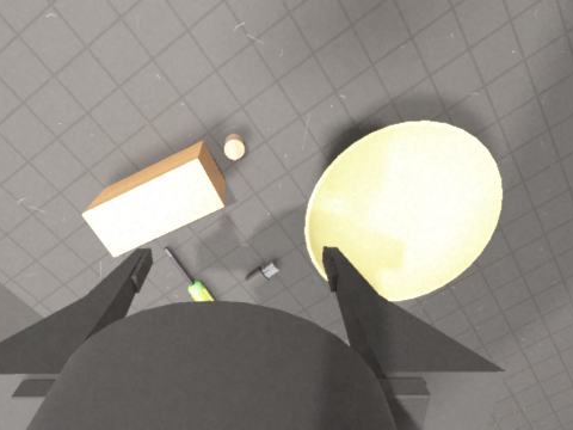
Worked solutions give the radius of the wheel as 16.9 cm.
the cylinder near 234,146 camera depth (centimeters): 31.8
